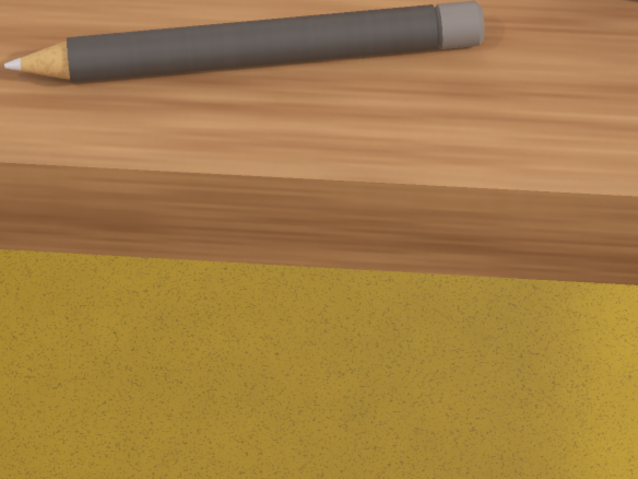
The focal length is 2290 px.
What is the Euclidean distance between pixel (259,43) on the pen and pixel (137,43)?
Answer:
around 2.3 cm
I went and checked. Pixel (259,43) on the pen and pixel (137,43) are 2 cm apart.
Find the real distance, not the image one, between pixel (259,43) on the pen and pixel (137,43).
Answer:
2 cm
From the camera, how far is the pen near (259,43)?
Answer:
around 37.4 cm
